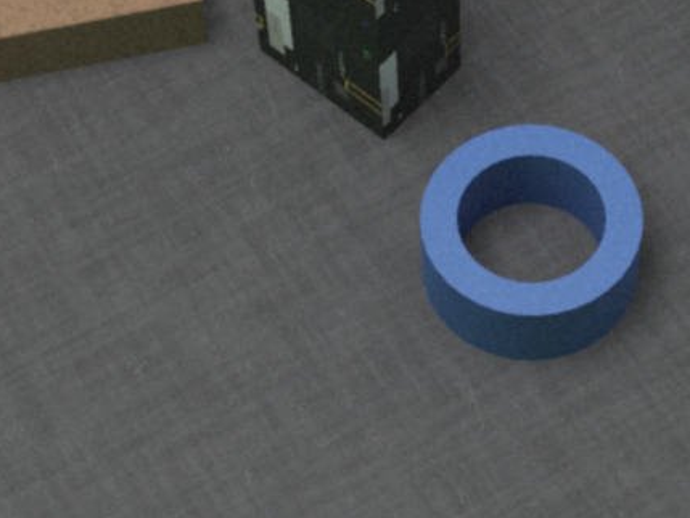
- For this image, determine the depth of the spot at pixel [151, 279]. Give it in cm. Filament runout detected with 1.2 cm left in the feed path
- 138 cm, roughly.
